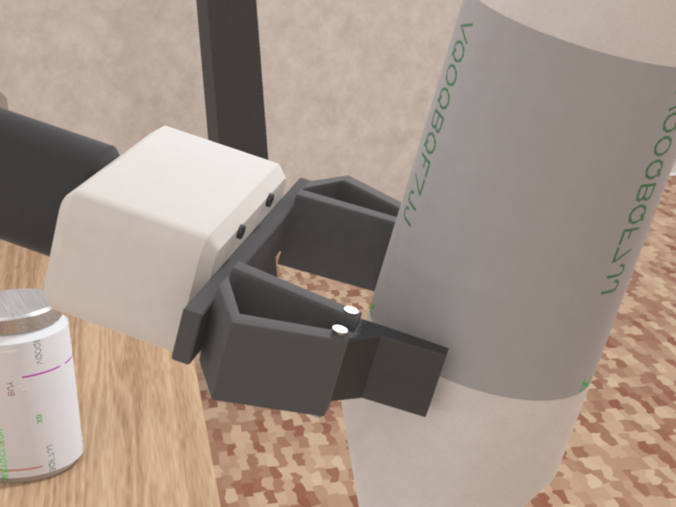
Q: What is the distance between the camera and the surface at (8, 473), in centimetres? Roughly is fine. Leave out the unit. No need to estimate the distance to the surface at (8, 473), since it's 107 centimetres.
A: 107
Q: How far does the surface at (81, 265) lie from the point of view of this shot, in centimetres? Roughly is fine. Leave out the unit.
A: 43
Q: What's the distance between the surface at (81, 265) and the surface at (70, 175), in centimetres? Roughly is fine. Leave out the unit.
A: 4
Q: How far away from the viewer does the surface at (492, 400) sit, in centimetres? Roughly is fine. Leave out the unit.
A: 43
